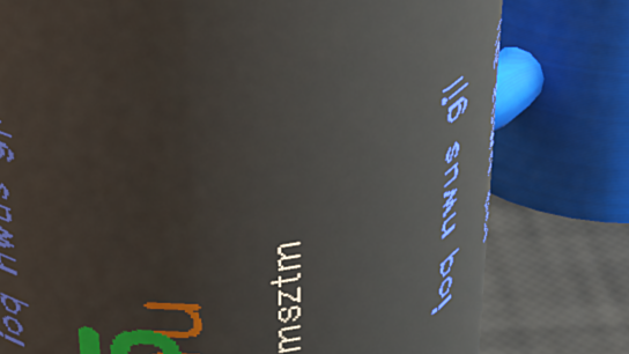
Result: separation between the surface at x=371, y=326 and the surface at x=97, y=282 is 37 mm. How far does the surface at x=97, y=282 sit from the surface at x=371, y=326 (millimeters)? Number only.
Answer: 37
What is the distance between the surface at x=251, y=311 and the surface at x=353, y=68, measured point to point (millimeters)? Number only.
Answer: 35
